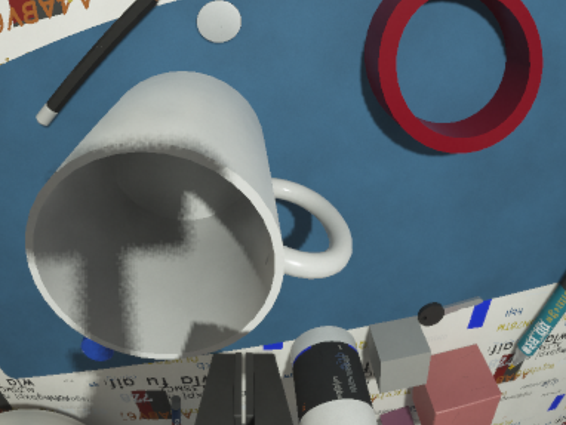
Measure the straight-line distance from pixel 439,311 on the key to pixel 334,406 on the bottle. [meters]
0.112 m
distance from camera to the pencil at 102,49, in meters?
0.189 m
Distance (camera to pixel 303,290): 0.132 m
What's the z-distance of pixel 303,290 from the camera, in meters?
0.132 m
